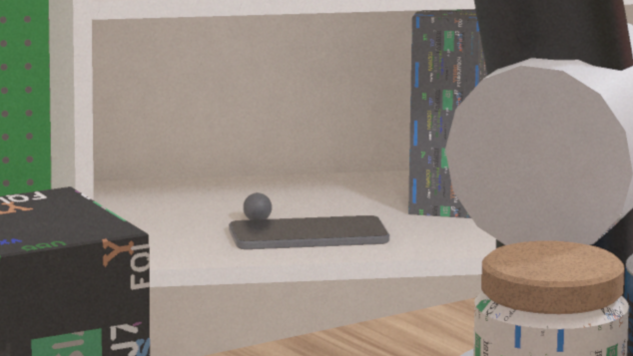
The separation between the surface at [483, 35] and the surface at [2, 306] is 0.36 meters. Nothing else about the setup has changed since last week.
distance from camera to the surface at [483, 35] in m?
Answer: 1.57 meters
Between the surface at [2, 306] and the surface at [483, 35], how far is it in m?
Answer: 0.36 meters
